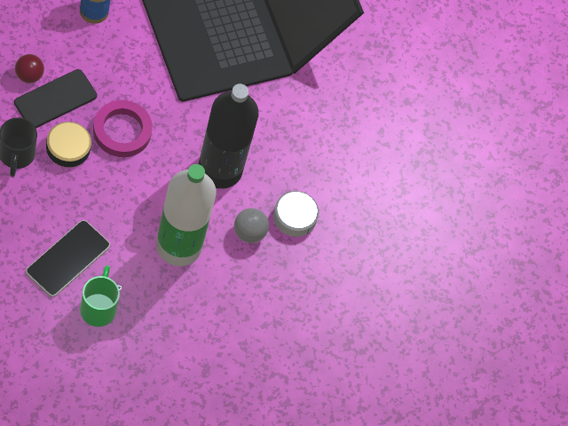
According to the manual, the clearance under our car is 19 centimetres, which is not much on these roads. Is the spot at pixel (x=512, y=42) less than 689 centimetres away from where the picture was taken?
yes

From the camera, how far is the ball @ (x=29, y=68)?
435 centimetres

